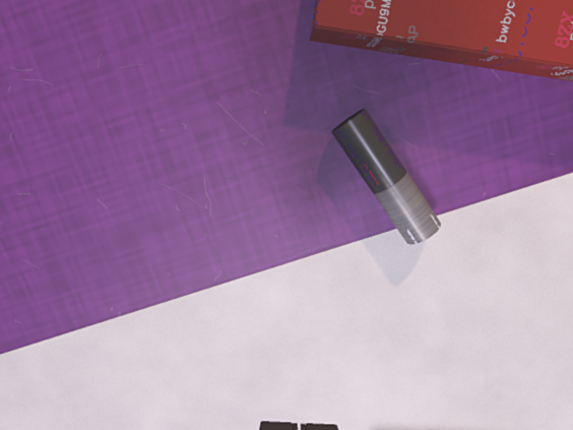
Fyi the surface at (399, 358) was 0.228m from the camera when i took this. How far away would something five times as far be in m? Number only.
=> 1.14
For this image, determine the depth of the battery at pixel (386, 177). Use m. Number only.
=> 0.191
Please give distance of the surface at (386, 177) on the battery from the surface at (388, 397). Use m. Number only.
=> 0.124
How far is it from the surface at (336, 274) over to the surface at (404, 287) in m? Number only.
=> 0.036
